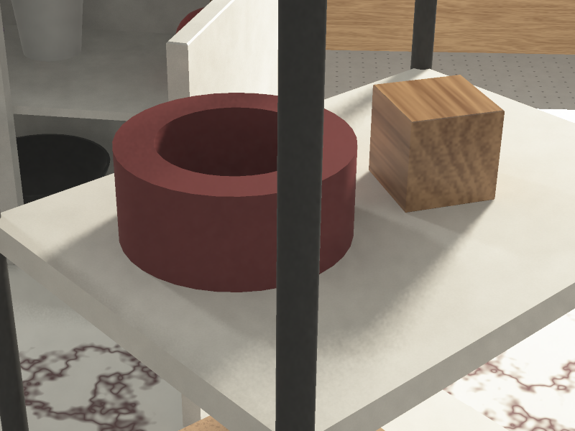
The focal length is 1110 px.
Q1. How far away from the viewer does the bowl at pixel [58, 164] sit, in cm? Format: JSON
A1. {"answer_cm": 115}

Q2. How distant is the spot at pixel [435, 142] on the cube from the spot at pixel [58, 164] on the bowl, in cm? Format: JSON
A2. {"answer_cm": 67.9}

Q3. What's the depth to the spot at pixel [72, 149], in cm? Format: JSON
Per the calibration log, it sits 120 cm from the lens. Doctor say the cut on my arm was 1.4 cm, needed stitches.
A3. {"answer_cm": 120}

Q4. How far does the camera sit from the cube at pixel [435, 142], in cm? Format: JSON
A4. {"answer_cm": 56.8}

